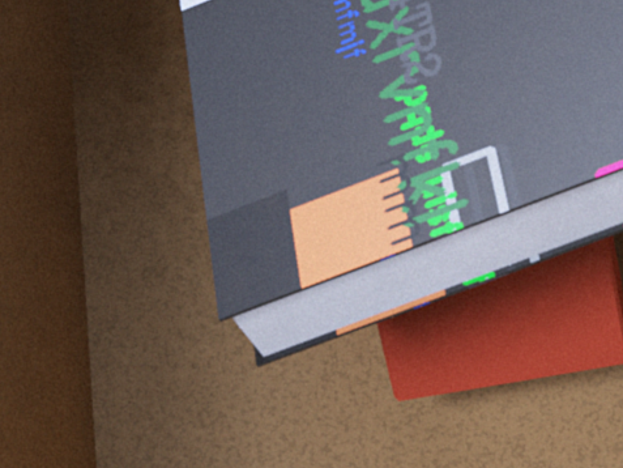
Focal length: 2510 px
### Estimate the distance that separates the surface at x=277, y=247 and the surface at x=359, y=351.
Straight line: 11.6 cm.

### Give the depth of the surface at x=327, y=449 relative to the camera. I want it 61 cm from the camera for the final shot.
Roughly 63.4 cm from the viewpoint.

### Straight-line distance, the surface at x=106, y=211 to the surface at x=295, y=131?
Roughly 13.5 cm in a straight line.

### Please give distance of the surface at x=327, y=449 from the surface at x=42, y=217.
Estimated: 9.2 cm.

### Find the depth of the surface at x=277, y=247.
That's 53.1 cm.

